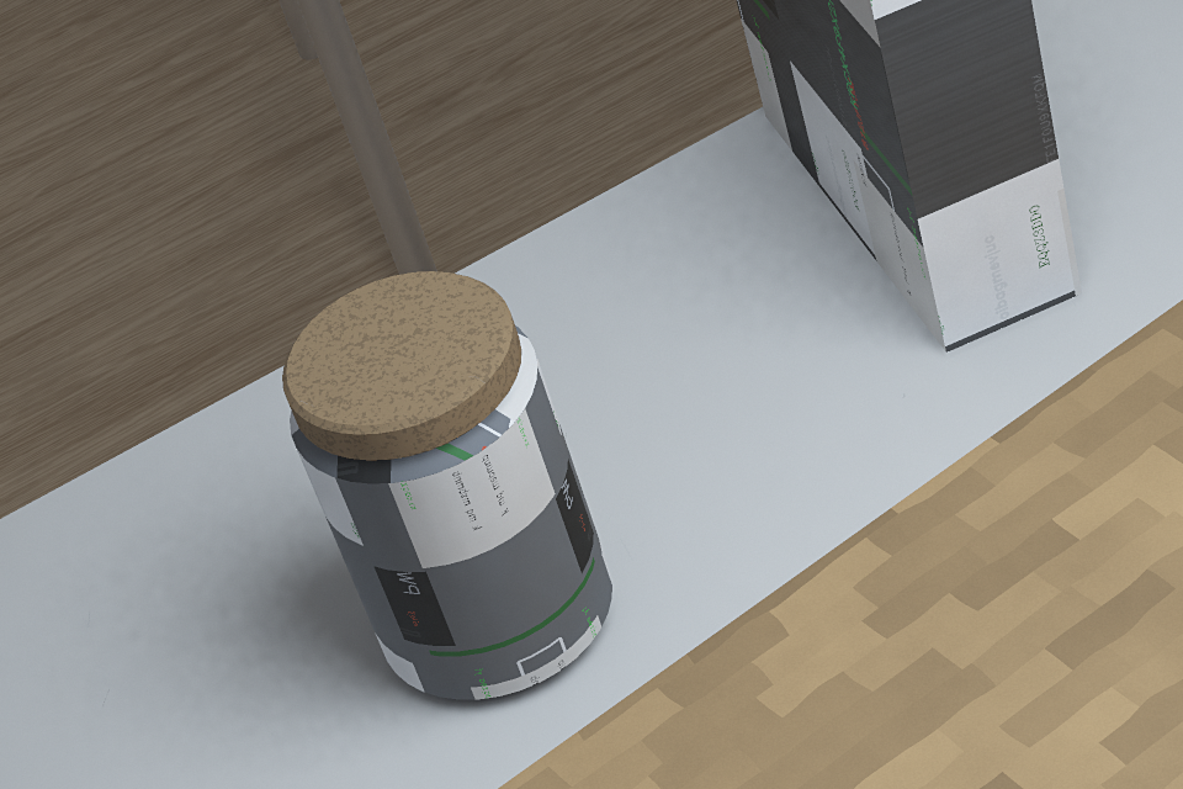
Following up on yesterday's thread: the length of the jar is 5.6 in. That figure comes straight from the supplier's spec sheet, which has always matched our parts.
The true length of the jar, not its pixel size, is 5.6 in.
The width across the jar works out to 3.1 in.
